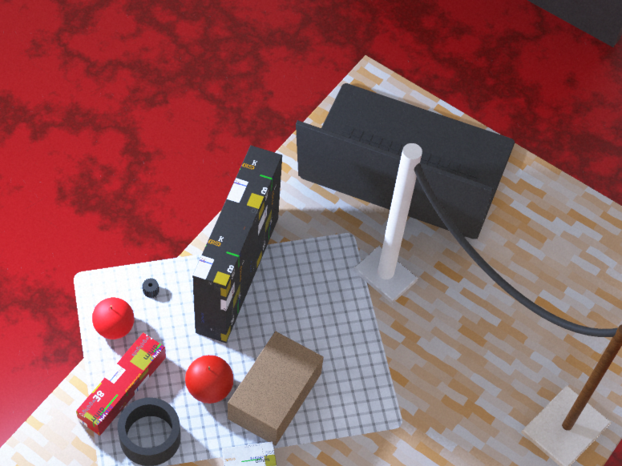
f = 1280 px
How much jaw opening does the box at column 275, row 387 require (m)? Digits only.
0.1
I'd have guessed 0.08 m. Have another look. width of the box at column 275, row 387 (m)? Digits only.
0.1
